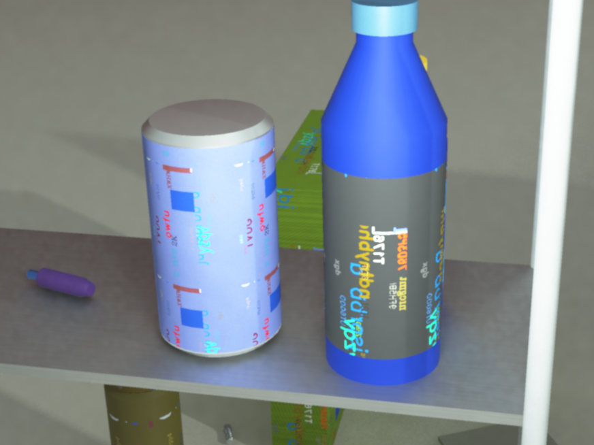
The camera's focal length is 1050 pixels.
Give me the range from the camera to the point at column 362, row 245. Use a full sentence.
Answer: The depth of the point at column 362, row 245 is 48.8 cm.
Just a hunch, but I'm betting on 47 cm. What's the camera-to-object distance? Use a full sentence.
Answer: The camera is separated from the point at column 362, row 245 by 48.8 cm.
